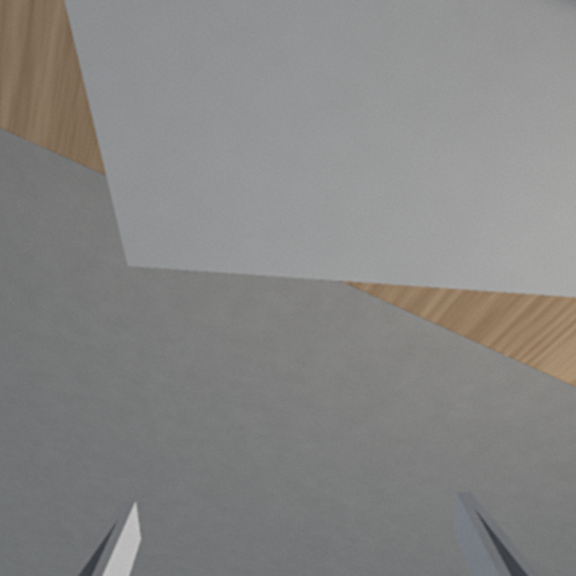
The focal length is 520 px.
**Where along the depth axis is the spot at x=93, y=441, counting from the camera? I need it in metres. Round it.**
1.86 metres.

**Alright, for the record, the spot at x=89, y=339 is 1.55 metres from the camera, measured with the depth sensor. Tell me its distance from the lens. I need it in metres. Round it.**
1.55 metres.

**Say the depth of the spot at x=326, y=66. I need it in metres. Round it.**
0.22 metres.

